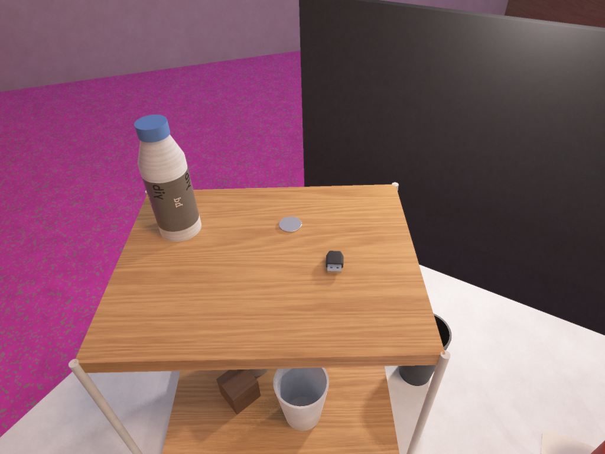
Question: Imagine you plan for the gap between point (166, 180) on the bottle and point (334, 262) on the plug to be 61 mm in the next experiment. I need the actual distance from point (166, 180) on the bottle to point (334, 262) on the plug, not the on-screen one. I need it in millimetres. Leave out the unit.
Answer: 184

